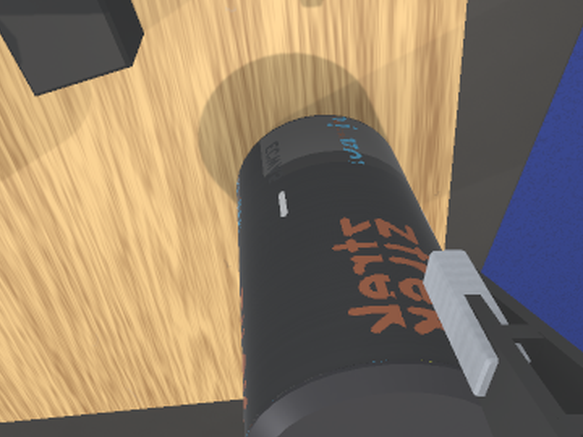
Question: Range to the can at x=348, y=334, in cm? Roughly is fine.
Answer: About 12 centimeters.

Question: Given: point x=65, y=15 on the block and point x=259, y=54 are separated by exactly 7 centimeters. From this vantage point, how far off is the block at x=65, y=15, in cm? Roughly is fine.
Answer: About 14 centimeters.

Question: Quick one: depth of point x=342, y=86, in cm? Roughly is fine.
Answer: About 20 centimeters.

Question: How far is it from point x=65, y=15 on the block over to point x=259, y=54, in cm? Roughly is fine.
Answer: 7 centimeters.

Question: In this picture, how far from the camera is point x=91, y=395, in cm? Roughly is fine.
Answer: About 30 centimeters.

